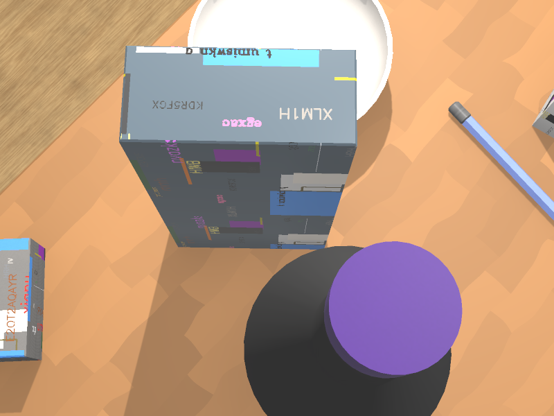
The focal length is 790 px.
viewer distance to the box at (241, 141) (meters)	0.297
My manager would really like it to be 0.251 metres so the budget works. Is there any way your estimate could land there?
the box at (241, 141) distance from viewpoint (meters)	0.297
